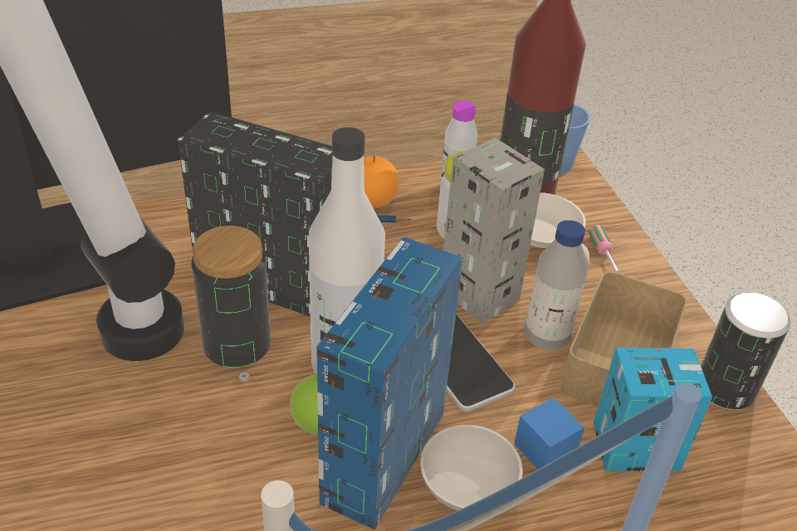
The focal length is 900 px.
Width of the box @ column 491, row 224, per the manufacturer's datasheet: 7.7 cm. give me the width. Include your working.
Real size = 7.7 cm, as given
So the width is 7.7 cm.
